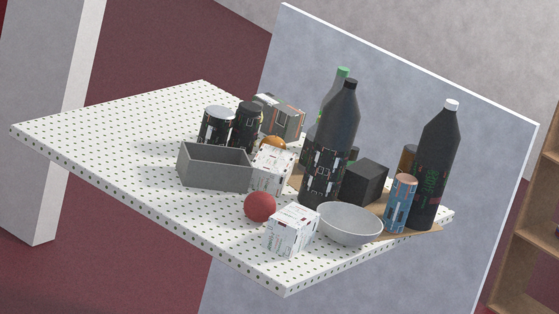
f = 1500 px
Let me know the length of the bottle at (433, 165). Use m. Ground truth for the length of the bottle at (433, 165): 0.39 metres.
0.39
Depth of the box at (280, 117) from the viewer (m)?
4.53
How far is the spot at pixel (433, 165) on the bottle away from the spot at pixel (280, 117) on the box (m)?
0.59
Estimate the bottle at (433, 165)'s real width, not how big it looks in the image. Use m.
0.11
